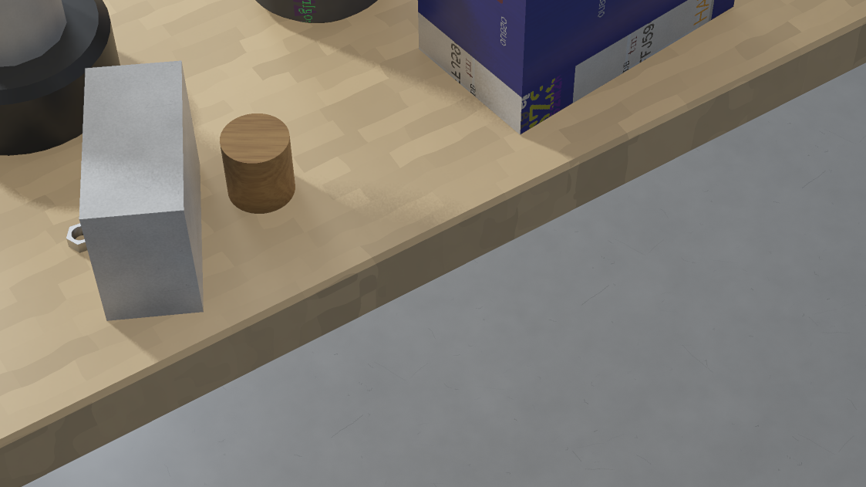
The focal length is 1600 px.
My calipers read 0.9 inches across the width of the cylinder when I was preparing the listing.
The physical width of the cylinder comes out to 0.9 inches.
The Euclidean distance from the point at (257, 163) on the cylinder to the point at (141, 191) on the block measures 2.1 inches.
